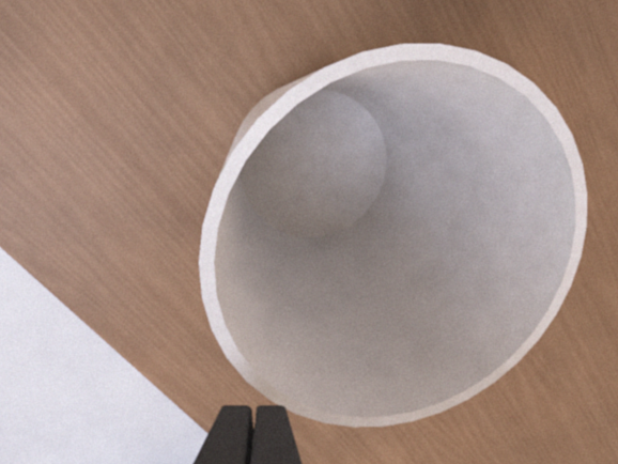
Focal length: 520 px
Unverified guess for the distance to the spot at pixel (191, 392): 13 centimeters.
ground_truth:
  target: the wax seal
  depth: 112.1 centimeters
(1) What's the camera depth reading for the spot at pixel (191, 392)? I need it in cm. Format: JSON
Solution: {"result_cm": 23}
